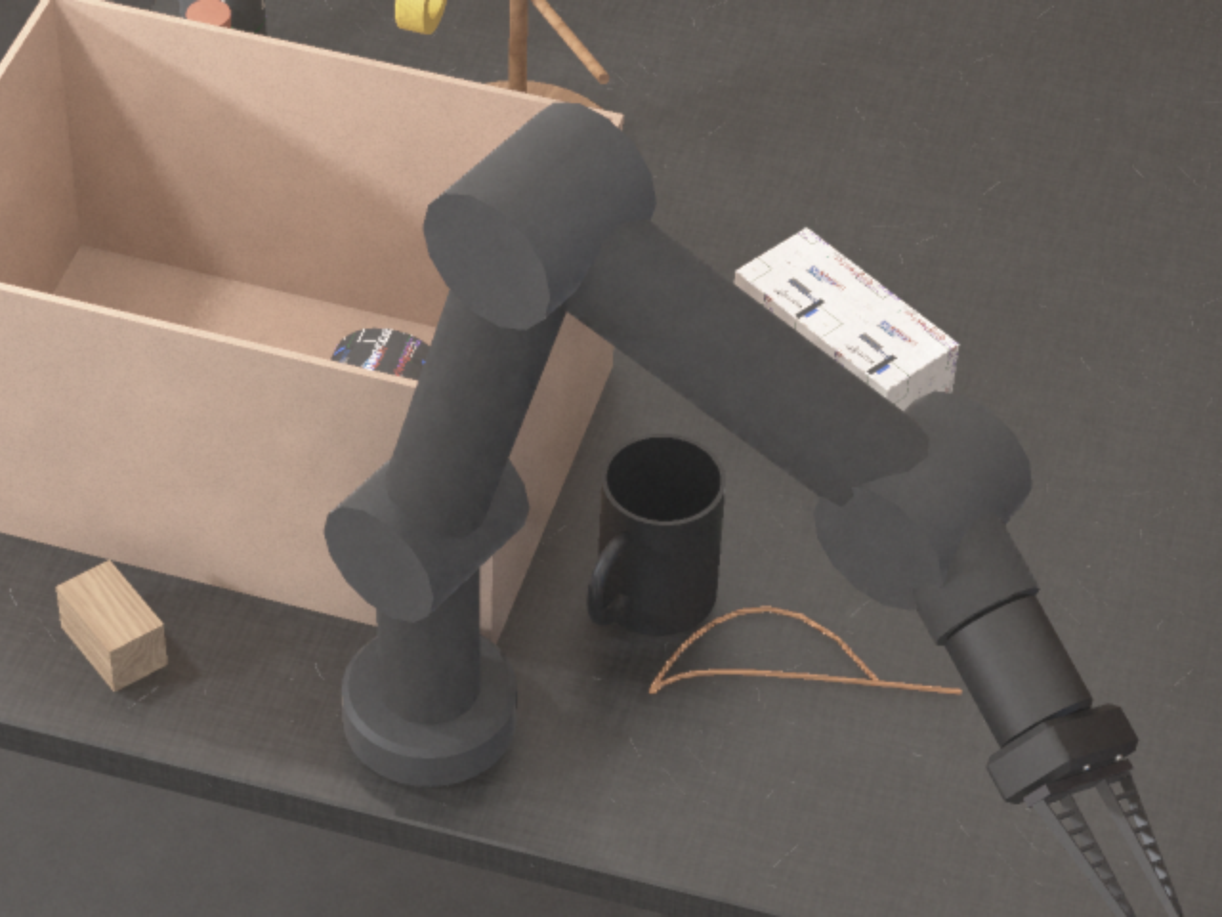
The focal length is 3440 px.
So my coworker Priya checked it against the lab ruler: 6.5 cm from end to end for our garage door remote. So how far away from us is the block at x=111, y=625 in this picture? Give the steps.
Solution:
True size ~ 7.3 cm
Edges: (74, 579), (150, 673)
Size in the image = sqrt((150 - 74)**2 + (673 - 579)**2) = 121 px
Depth = focal length * true size / size in the image = 3440 * 7.3 / 121 = 207.5 cm
